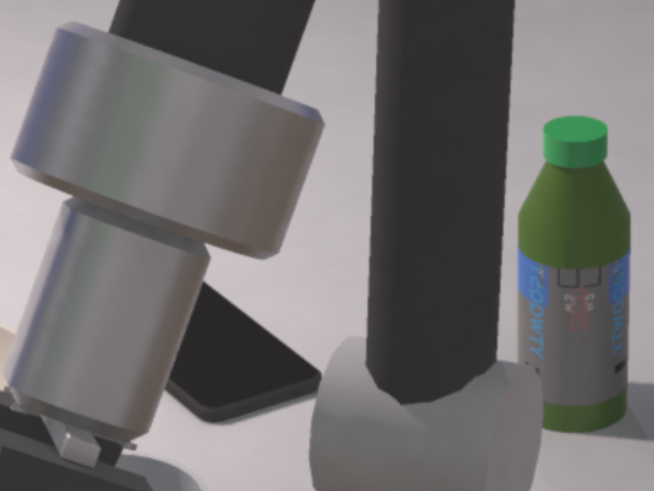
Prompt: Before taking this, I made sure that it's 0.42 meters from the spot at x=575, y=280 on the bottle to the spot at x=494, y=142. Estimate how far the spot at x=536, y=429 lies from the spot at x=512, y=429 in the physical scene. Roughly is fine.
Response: 0.04 meters

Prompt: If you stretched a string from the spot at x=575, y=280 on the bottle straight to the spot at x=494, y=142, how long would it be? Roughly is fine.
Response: 0.42 meters

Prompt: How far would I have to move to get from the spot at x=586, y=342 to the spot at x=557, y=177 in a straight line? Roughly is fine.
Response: 0.1 meters

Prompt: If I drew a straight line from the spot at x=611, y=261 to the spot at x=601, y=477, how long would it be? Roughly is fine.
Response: 0.12 meters

